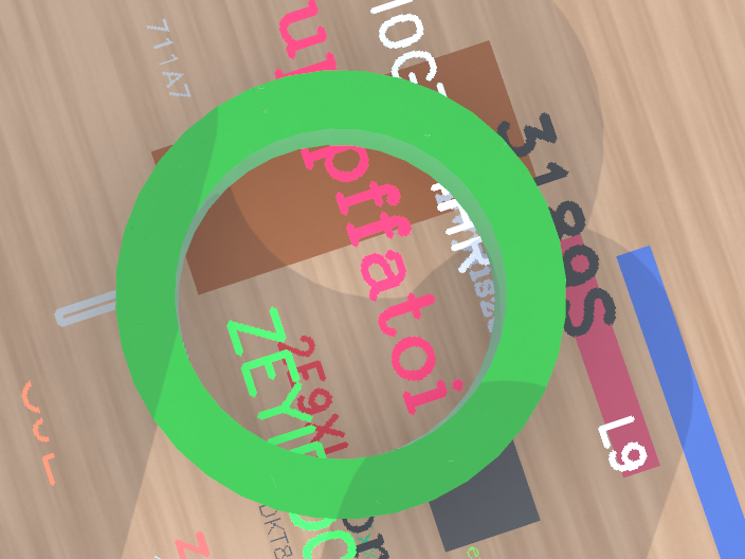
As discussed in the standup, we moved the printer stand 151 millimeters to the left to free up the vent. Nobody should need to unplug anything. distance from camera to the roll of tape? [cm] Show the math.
Real span ≈ 10.3 cm
Edge pixels: (116, 294), (565, 294)
Apparent span = 565 − 116 = 449 px
Focal length ≈ 2180 px
Distance from the camera = focal length × real span ÷ apparent span = 2180 × 10.3 ÷ 449 = 50.0 cm
